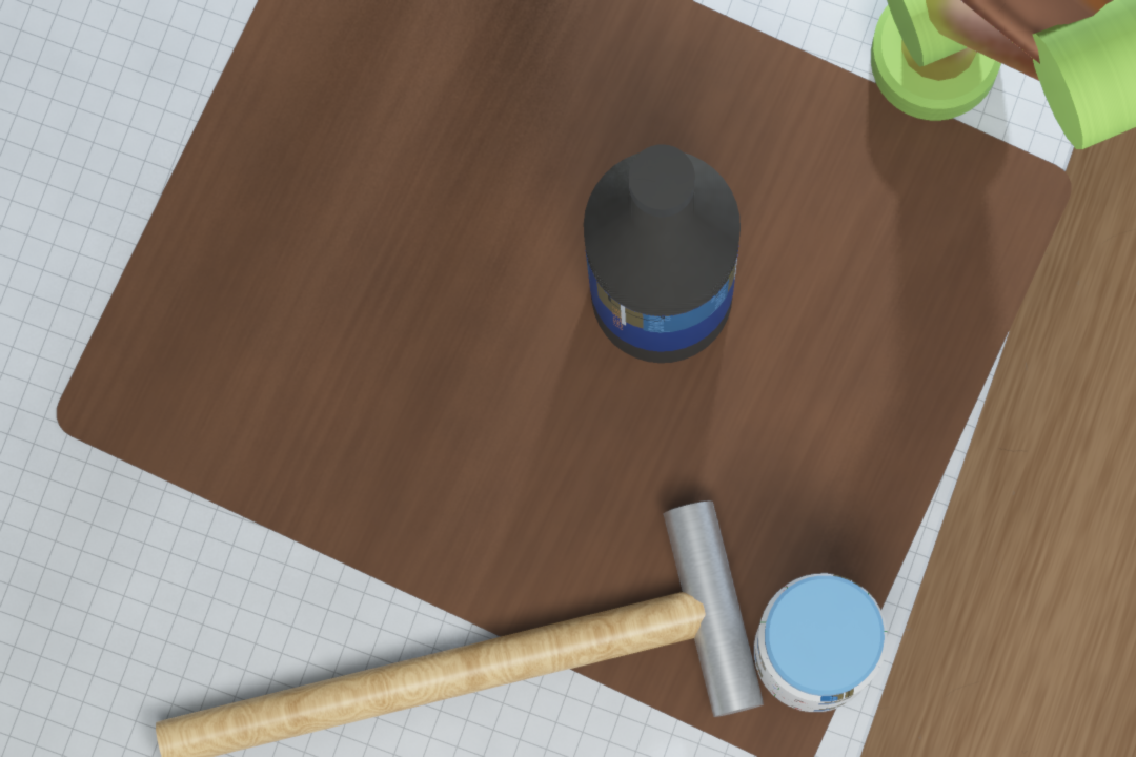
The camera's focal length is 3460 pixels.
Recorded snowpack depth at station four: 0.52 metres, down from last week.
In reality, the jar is 0.06 metres wide.
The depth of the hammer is 1.8 metres.
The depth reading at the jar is 1.71 metres.
